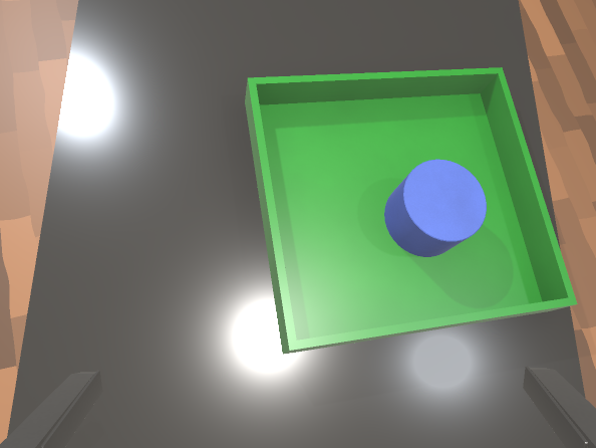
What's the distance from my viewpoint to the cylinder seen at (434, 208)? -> Approximately 0.34 m
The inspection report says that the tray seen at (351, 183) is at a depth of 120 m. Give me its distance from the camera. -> About 0.382 m, going by the photo. Is 120 m a typo?
